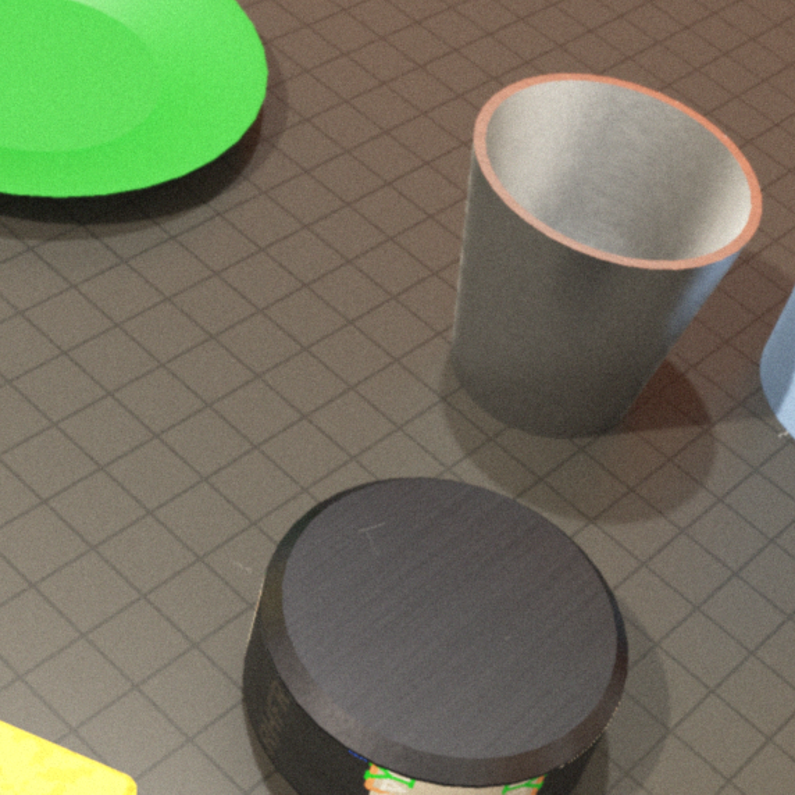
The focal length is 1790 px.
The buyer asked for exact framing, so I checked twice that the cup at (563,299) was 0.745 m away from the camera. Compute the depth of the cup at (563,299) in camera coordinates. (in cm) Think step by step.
Distance from the camera ≈ 74.5 cm (your figure)
There's nothing to calculate: the depth is 74.5 cm.
